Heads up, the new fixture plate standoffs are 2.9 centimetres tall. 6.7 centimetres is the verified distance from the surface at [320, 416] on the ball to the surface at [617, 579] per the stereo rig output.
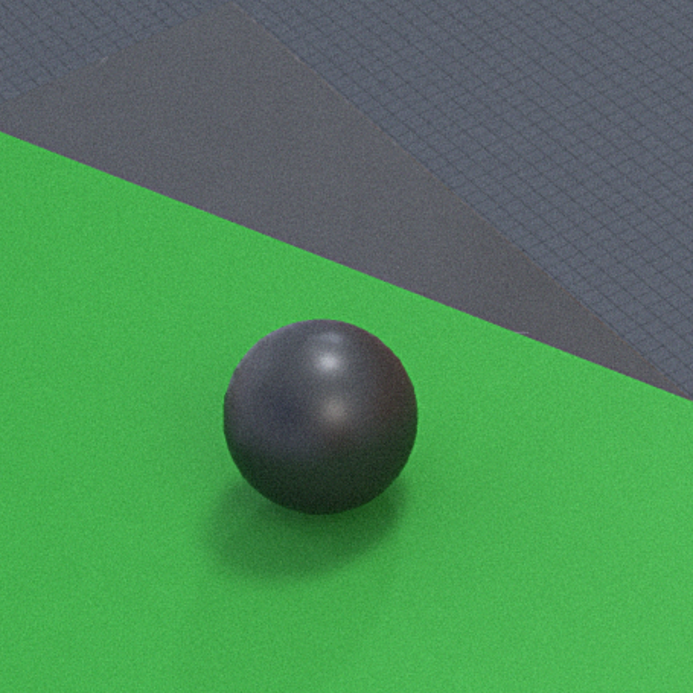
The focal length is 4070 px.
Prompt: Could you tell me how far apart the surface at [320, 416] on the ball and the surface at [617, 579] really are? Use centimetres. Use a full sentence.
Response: The surface at [320, 416] on the ball and the surface at [617, 579] are 6.7 centimetres apart.

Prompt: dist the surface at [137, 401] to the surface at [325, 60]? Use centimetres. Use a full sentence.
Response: Between the surface at [137, 401] and the surface at [325, 60], the distance is 210.7 centimetres.

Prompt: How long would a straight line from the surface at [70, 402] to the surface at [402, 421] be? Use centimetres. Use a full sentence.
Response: A straight line from the surface at [70, 402] to the surface at [402, 421] would be 9.5 centimetres long.

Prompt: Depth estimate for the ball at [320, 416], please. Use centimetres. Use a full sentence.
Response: The ball at [320, 416] has a depth from the camera of 81.1 centimetres.

